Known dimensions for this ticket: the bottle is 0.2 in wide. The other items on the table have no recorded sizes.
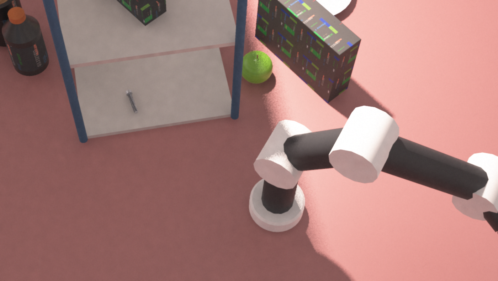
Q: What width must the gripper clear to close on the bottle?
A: That 0.2 in doesn't fit this picture. I'd estimate 0.2 ft.
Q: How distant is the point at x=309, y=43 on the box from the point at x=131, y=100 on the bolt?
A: Approx. 1.2 ft.
